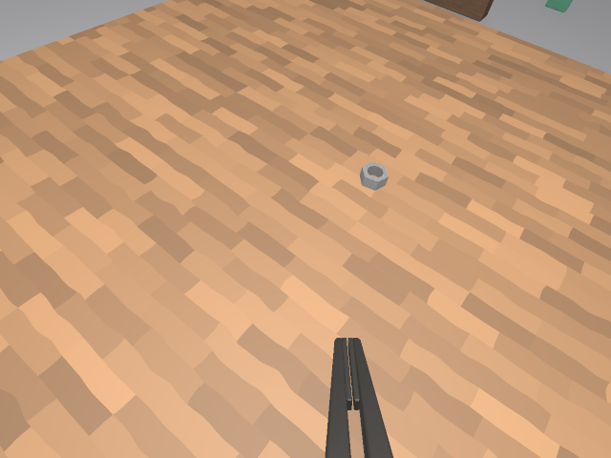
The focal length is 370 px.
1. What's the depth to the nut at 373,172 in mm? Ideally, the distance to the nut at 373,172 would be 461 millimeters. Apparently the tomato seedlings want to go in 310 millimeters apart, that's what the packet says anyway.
Its depth is about 397 millimeters.
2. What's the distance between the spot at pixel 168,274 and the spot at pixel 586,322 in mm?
Roughly 359 millimeters.
